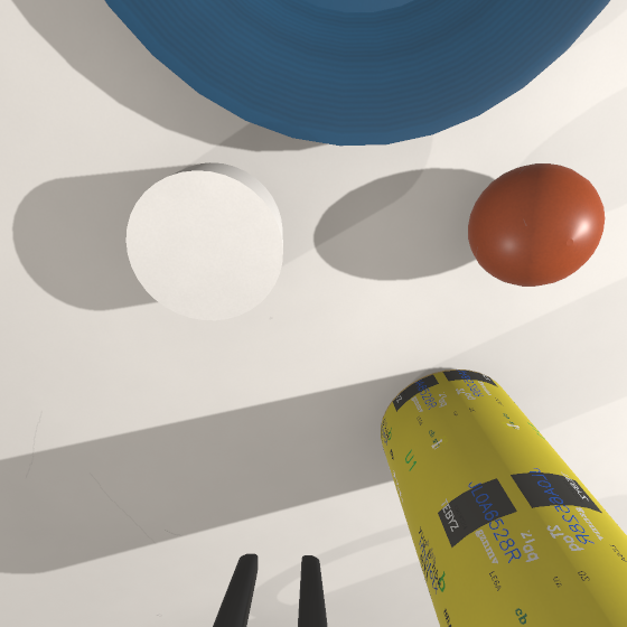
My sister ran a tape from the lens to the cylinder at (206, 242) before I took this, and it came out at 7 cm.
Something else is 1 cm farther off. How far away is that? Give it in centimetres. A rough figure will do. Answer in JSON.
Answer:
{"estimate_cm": 8}
